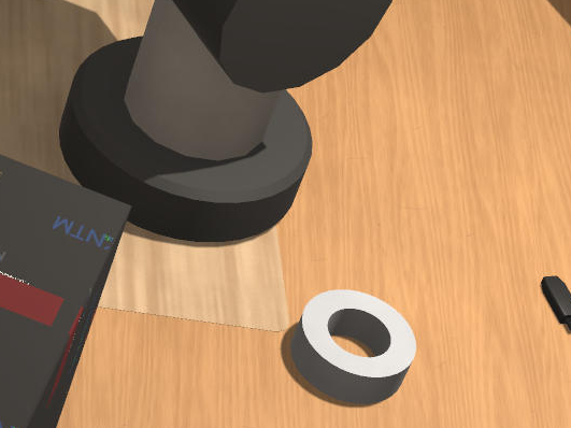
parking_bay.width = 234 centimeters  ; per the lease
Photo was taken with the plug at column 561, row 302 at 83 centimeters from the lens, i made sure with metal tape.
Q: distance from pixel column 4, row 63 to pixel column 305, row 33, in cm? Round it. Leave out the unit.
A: 15
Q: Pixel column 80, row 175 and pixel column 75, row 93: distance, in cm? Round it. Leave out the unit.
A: 3
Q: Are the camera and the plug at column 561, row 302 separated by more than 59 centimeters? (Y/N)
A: Y.
